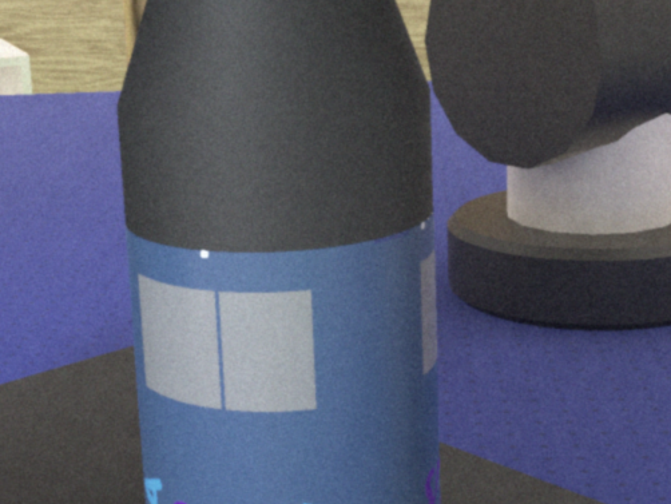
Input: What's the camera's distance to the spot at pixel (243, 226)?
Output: 250 millimeters
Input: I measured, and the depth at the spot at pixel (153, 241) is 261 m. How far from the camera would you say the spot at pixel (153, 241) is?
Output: I think there's been a mix-up: it looks like 261 millimeters, not 261 m.
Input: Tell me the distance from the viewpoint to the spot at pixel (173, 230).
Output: 256 millimeters
